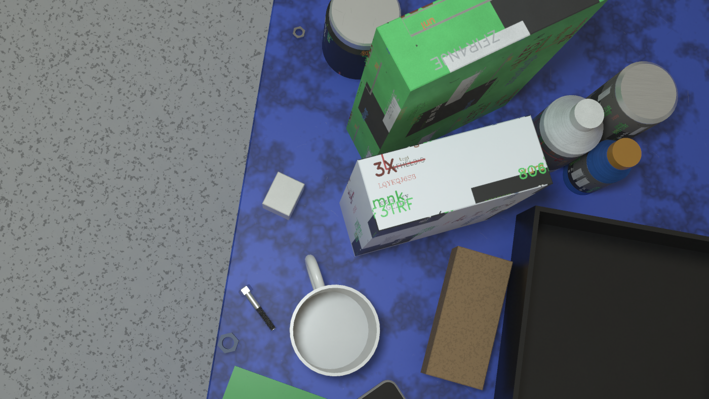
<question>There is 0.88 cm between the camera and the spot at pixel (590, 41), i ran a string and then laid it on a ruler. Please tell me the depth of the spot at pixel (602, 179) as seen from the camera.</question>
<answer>approx. 0.769m</answer>
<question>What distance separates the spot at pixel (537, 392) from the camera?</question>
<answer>approx. 0.799m</answer>
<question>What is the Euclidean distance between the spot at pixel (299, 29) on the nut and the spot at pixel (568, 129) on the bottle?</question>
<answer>approx. 0.321m</answer>
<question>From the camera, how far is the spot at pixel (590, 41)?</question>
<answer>0.88 cm can't be right. It looks like about 0.88m.</answer>
